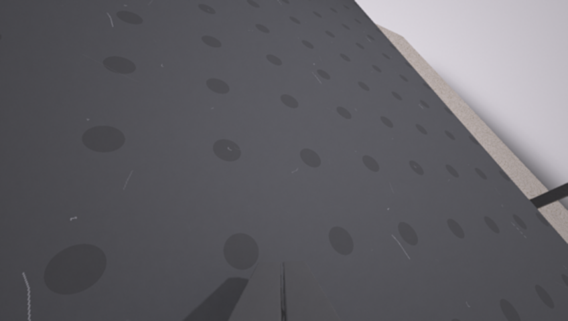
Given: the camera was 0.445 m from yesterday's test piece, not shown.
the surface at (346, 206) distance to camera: 0.143 m
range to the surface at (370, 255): 0.129 m
